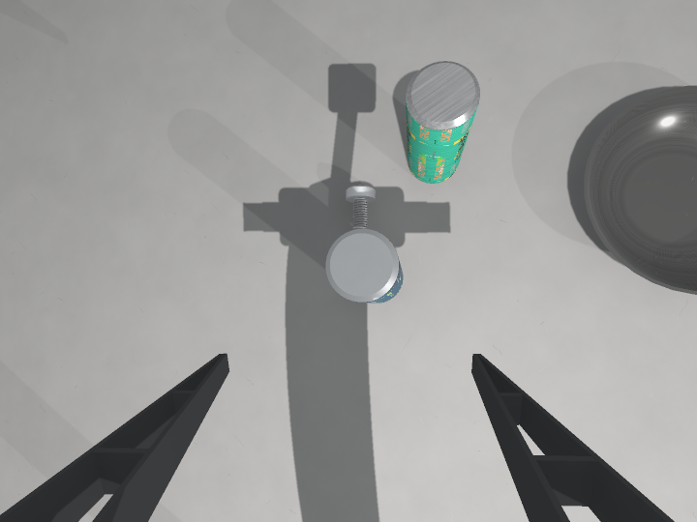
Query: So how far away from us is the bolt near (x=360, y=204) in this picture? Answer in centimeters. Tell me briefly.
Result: Maybe 39.6 cm.
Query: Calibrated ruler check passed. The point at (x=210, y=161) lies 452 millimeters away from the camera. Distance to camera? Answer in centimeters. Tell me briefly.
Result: 45.2 cm.
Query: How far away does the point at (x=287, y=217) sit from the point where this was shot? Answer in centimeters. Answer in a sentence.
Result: The depth is 42.9 cm.
